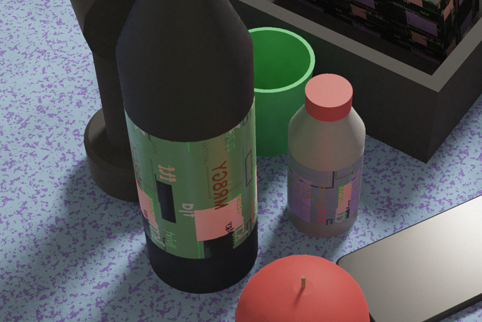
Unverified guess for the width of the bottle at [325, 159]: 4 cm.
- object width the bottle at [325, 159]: 5 cm
